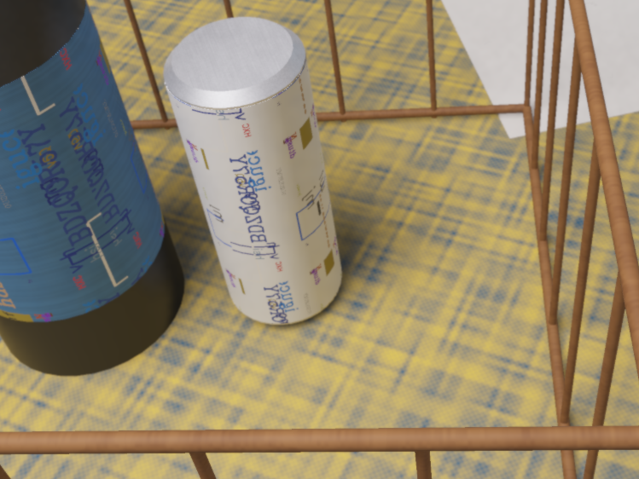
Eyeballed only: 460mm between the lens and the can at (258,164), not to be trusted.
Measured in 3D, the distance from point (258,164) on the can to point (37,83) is 82mm.
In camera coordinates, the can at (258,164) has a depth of 351mm.
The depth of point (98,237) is 374mm.
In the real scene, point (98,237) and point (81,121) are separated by 52mm, point to point.
